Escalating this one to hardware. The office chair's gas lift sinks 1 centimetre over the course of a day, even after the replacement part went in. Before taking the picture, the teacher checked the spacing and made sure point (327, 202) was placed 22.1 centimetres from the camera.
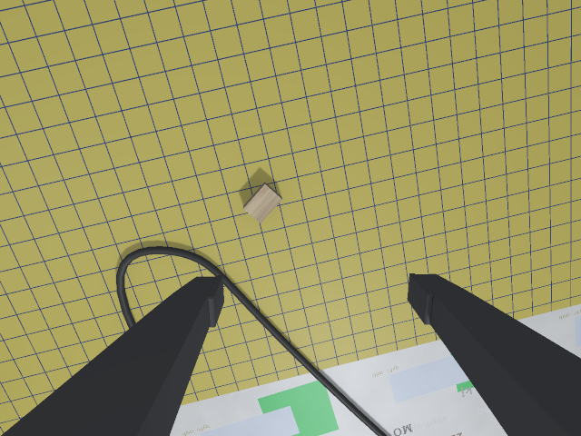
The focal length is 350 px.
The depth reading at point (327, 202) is 22.1 centimetres.
